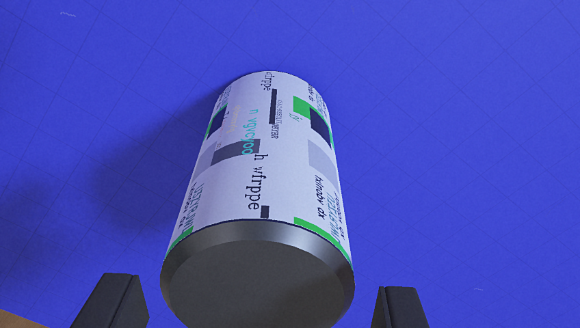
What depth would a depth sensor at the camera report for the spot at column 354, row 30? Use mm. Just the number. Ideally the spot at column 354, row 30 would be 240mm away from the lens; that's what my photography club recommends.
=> 208
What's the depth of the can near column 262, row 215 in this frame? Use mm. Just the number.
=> 124
